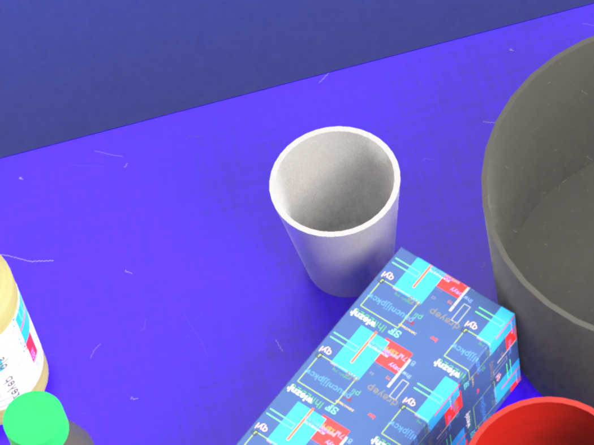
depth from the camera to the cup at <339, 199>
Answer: It's 1.48 m away.
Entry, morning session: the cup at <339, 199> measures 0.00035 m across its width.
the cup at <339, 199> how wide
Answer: It looks closer to 0.07 m, so I'd double-check that 0.00035 m.
